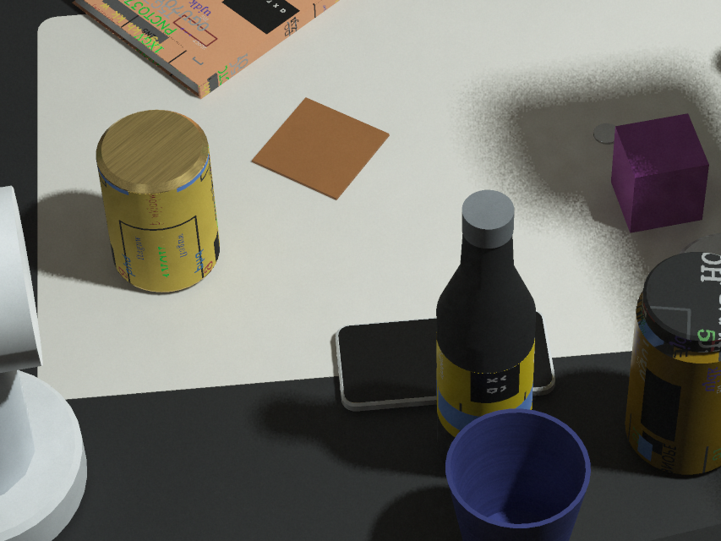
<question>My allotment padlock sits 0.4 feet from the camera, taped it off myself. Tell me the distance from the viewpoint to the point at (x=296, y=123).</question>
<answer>Approx. 5.7 feet</answer>
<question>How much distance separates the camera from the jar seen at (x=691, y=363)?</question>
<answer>Approx. 4.7 feet</answer>
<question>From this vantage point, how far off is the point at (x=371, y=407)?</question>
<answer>Approx. 5.2 feet</answer>
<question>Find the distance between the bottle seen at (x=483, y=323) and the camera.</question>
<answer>Approx. 4.7 feet</answer>
